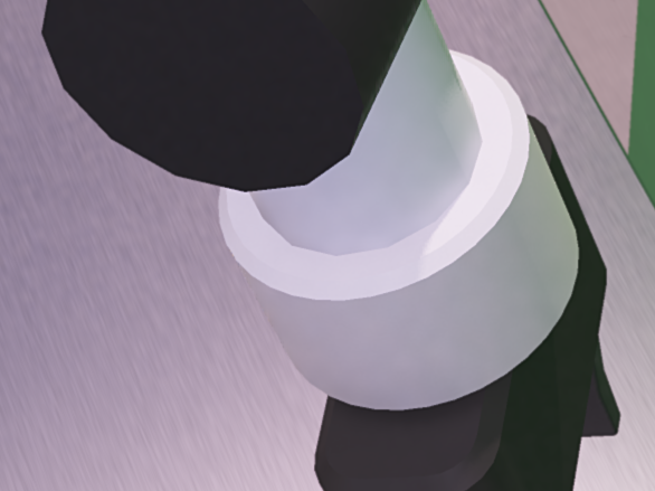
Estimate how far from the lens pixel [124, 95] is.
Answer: 71.2 cm
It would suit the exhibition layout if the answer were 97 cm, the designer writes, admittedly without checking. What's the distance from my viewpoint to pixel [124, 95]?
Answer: 71.2 cm
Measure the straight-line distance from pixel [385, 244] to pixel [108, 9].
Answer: 9.4 cm
